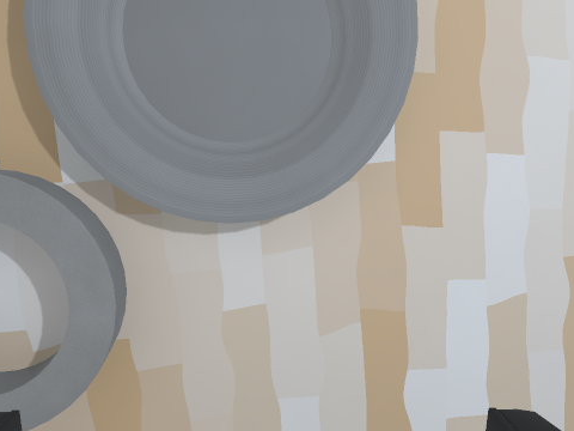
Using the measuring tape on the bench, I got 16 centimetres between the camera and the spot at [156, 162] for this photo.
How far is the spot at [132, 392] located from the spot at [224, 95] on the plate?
Approximately 12.8 centimetres.
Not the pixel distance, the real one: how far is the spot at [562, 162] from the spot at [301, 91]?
Approximately 12.2 centimetres.
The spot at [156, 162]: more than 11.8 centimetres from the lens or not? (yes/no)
Yes.
